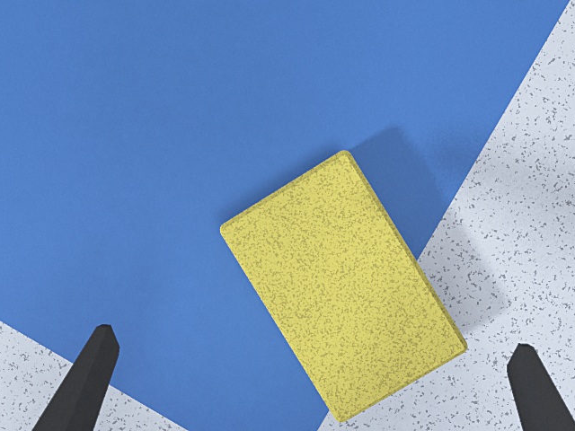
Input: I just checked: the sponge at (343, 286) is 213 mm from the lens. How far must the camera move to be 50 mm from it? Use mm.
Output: 163 mm
